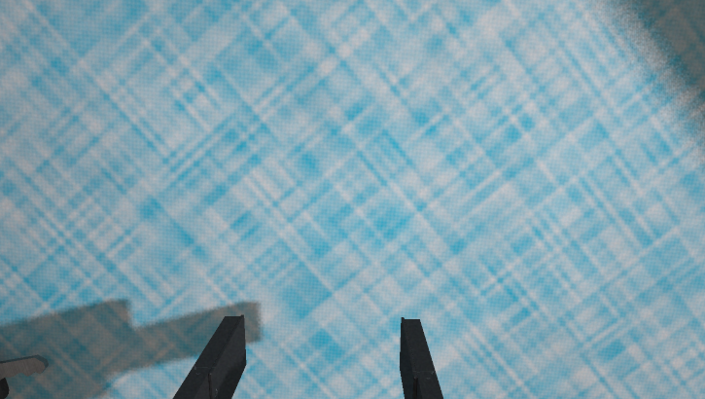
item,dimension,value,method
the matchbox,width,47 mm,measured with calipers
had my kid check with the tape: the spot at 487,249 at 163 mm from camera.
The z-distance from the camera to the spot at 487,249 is 163 mm.
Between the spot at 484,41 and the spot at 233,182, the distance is 108 mm.
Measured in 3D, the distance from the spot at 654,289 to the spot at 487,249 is 71 mm.
